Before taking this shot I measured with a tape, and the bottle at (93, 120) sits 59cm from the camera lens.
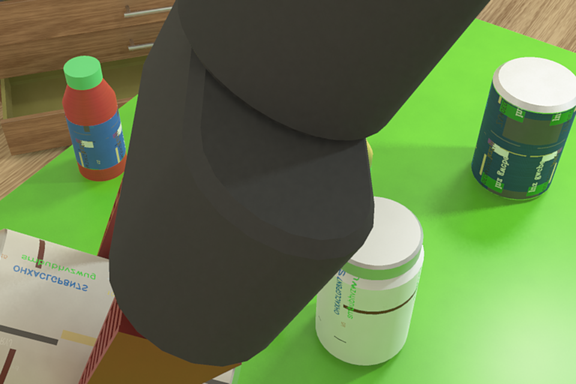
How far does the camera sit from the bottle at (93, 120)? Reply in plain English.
Using the given value, 59cm.
